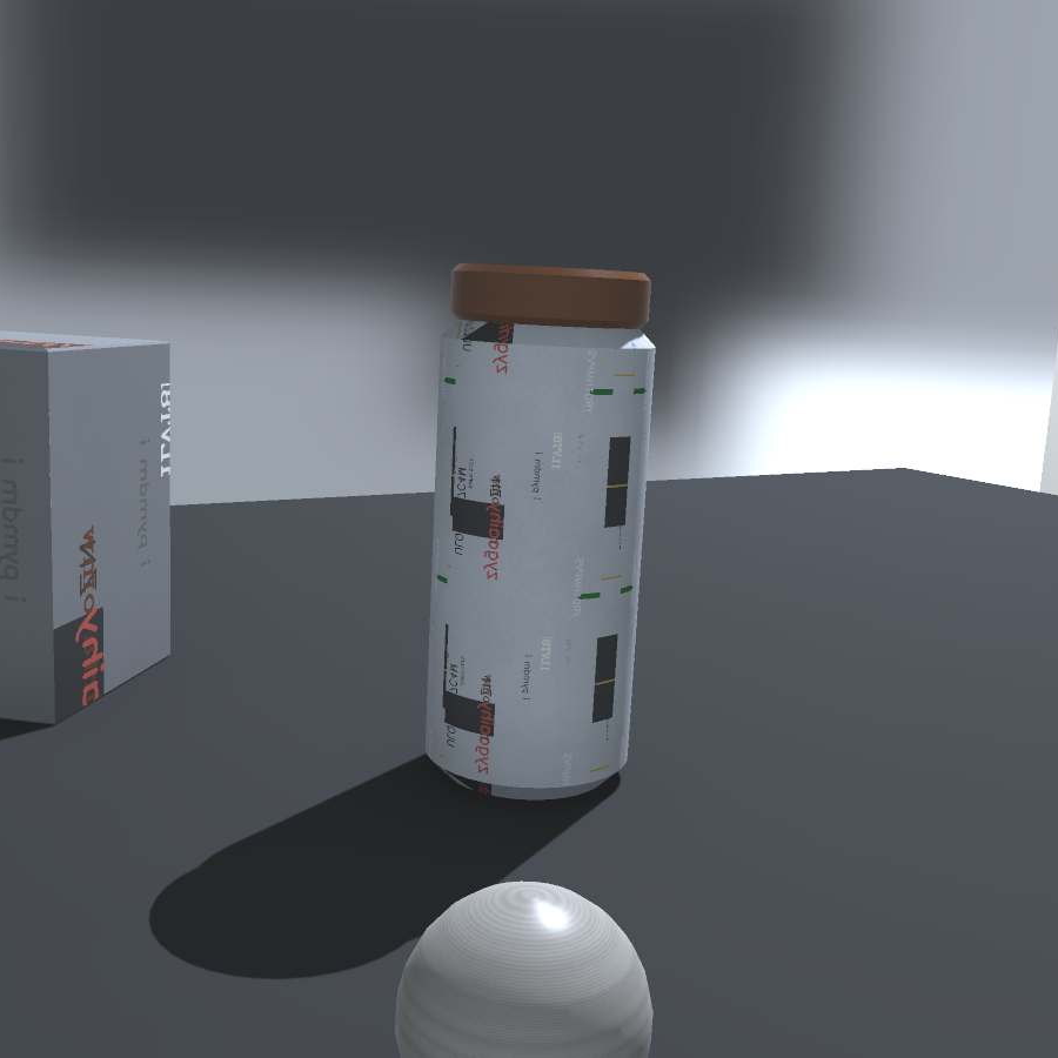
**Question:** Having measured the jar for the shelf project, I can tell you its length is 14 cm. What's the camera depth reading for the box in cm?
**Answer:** 37.3

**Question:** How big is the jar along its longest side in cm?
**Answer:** 14

